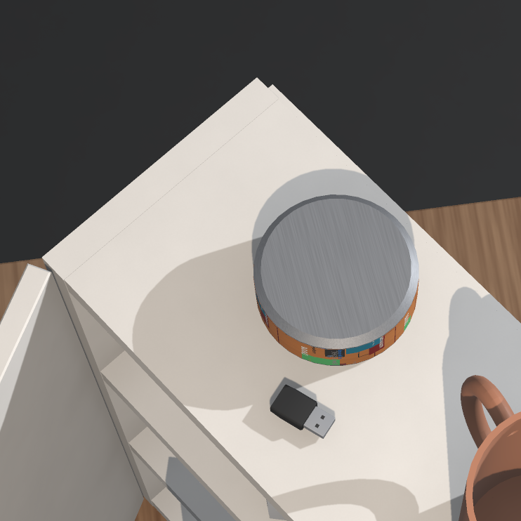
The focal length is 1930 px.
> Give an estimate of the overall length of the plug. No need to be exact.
3 centimeters
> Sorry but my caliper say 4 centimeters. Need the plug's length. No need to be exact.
4 centimeters
